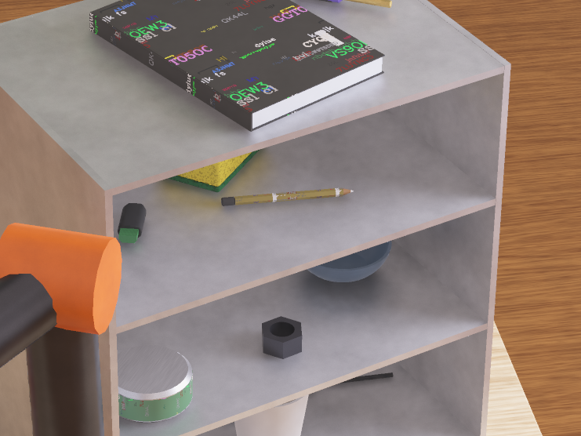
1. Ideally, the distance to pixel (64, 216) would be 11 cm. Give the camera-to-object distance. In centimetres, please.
~243 cm
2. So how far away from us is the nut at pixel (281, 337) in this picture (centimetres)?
~263 cm
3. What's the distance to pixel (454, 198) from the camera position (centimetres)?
~260 cm
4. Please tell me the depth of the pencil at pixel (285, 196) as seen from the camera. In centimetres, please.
~259 cm
